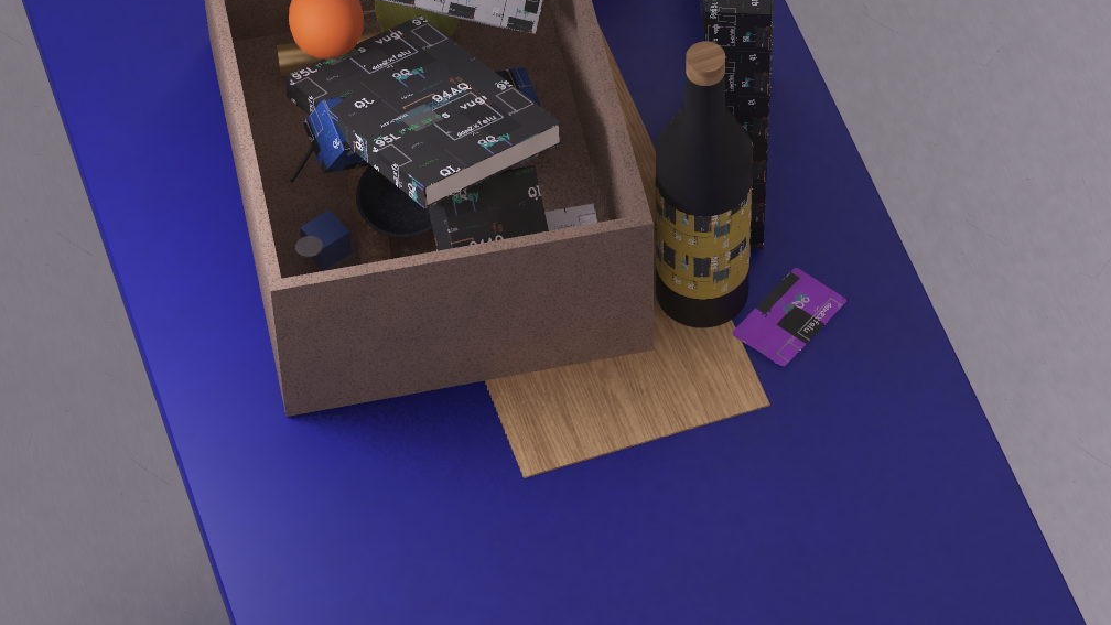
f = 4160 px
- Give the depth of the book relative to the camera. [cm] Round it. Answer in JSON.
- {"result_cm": 333}
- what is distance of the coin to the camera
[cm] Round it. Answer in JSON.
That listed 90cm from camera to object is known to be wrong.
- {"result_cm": 338}
